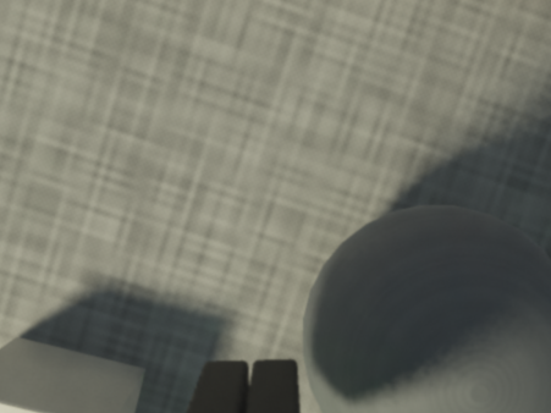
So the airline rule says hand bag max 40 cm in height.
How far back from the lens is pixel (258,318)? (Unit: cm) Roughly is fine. 18 cm.
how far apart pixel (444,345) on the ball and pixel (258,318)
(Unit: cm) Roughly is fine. 8 cm.
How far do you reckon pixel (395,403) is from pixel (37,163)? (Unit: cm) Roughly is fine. 12 cm.
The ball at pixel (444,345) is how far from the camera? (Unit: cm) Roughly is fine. 12 cm.
